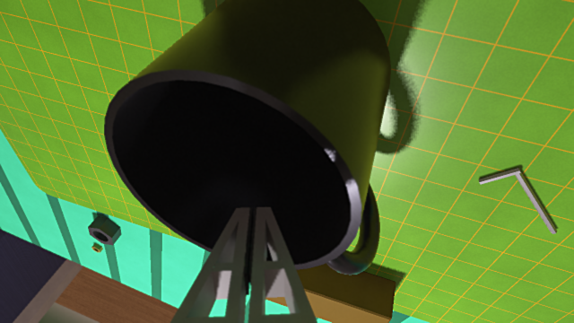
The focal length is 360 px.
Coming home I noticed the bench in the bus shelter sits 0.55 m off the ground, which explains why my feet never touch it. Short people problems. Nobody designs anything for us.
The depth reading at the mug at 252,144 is 0.2 m.
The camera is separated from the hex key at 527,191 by 0.18 m.
